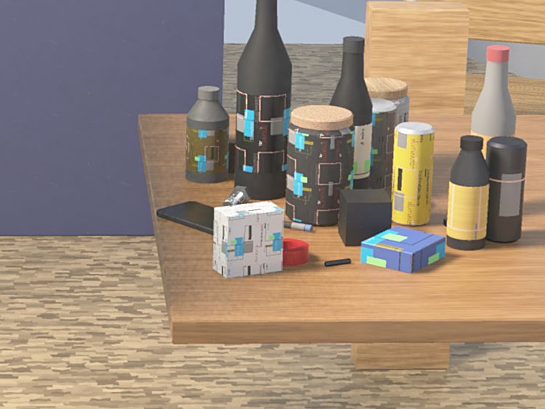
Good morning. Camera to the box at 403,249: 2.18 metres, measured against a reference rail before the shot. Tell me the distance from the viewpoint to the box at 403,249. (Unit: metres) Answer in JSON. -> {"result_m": 2.18}
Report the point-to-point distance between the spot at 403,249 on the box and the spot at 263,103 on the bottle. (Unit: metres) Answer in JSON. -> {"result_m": 0.29}
